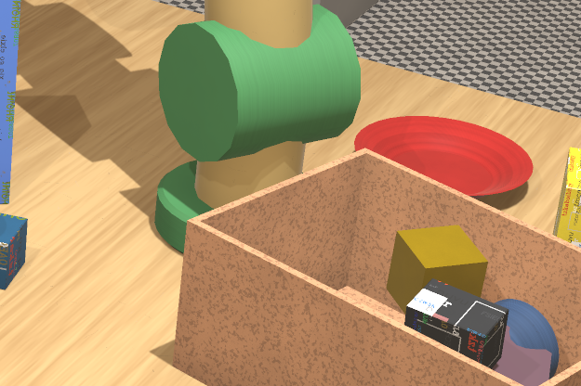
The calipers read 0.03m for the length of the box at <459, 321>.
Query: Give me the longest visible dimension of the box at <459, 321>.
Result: 0.03m
